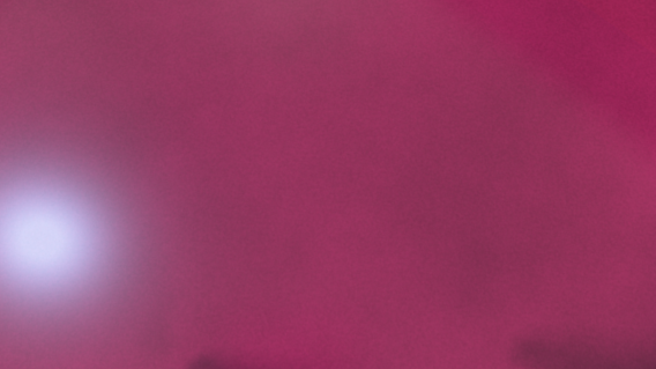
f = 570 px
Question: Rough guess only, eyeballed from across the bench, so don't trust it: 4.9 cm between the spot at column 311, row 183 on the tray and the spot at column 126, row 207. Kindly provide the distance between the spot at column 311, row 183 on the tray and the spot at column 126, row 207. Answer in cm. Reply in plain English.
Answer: Close to 4.2 cm.

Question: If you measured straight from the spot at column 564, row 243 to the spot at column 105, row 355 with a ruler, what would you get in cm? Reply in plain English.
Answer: Straight line: 10.4 cm.

